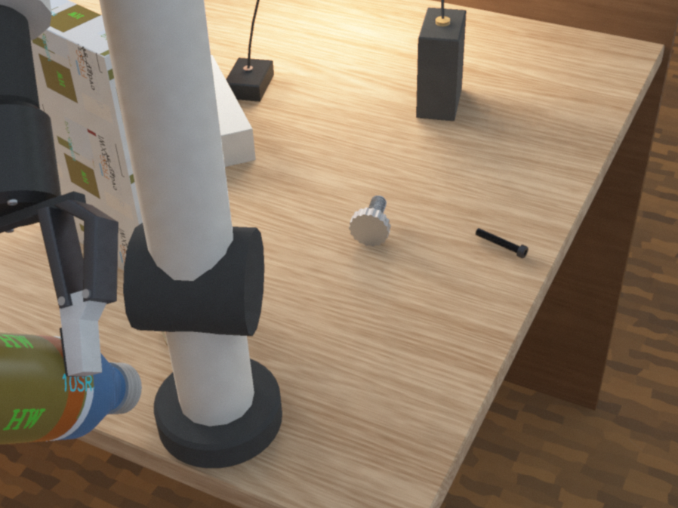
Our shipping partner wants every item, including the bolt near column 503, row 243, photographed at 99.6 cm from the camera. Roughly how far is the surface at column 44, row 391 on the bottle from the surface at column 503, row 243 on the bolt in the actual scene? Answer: 75.6 cm
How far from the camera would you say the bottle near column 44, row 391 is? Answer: 47.7 cm
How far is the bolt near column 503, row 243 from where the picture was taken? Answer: 115 cm
